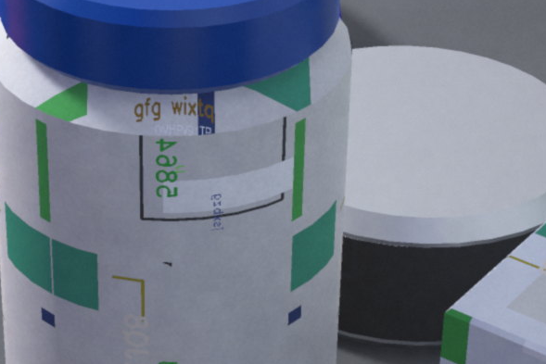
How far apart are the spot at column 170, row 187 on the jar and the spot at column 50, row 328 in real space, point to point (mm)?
40
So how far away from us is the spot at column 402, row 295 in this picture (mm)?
431
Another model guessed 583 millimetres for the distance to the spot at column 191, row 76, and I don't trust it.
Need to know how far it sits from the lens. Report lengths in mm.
312
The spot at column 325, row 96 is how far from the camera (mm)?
327
